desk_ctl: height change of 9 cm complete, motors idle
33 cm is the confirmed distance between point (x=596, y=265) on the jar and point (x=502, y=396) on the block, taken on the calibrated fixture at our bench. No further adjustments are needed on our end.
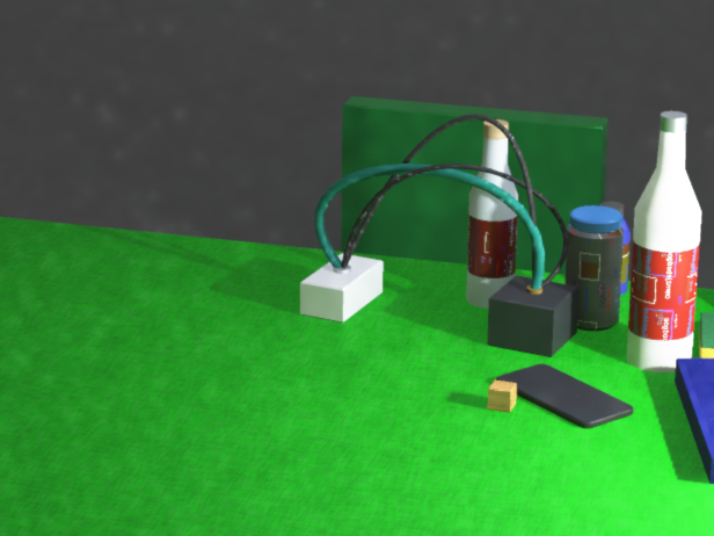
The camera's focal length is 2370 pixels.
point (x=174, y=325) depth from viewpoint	347 cm.
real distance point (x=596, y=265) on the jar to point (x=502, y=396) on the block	33 cm.
